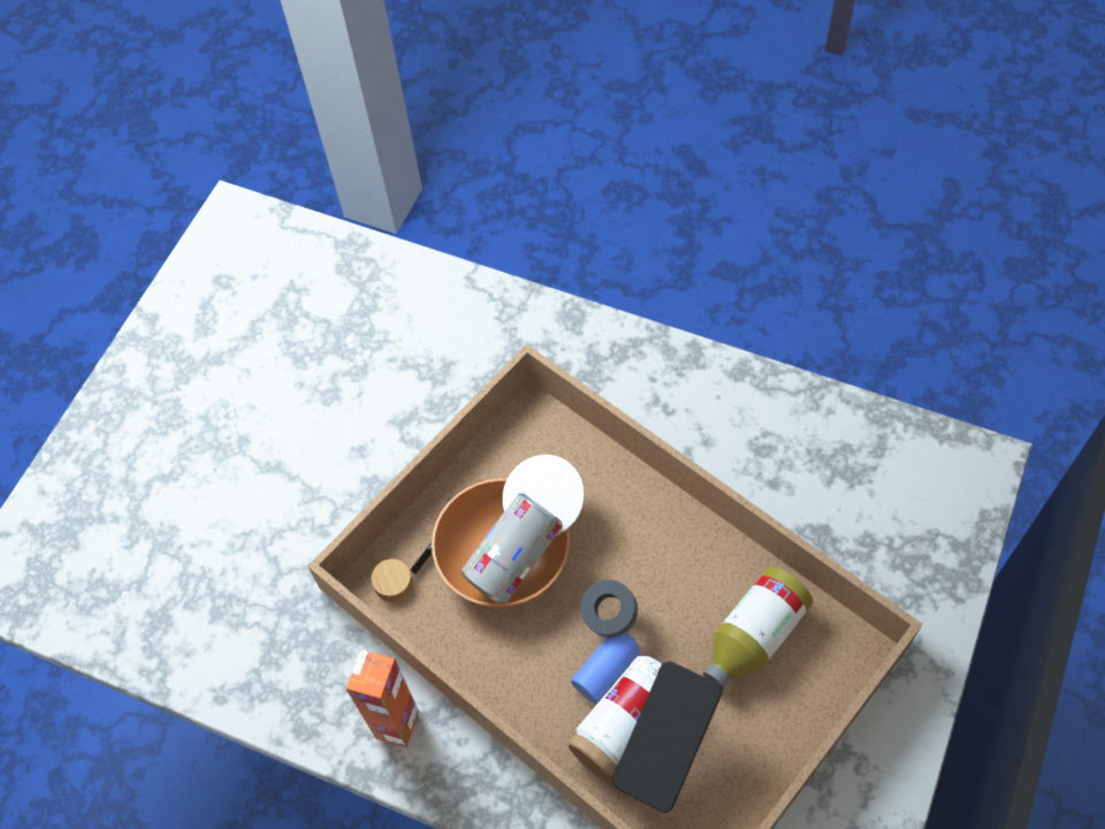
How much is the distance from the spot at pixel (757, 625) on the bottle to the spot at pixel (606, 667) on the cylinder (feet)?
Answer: 0.6 ft.
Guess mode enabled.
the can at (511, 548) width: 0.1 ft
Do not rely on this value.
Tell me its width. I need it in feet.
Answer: 0.2 ft.
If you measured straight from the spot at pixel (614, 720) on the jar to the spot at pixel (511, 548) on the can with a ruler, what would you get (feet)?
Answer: 0.7 ft.
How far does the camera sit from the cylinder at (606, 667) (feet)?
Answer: 5.1 ft.
